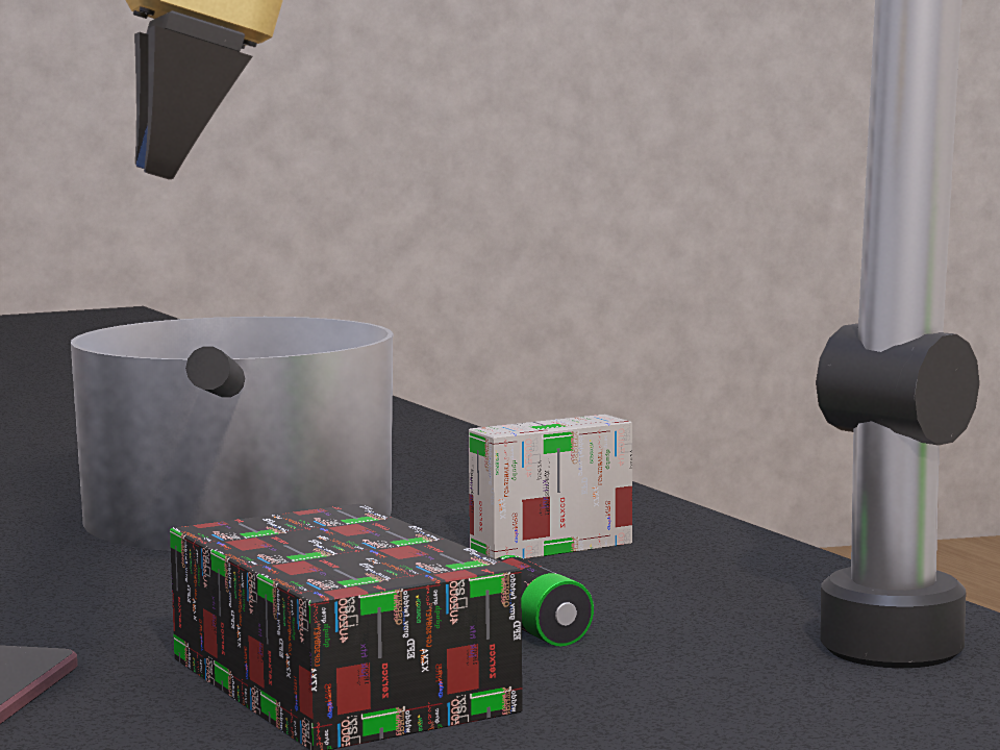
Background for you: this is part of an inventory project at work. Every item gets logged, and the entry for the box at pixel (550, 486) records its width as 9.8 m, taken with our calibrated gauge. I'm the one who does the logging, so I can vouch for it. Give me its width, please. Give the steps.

9.8 m can't be right, so I'll go by the picture.
Distance from the camera ≈ 118.6 cm
Endpoints: (469, 488), (631, 485)
Span in pixels = √((631 - 469)² + (488 - 485)²) = 162 px
Focal length ≈ 2030 px
Real span = distance from the camera × span in pixels / focal length = 118.6 × 162 / 2030 = 9.5 cm
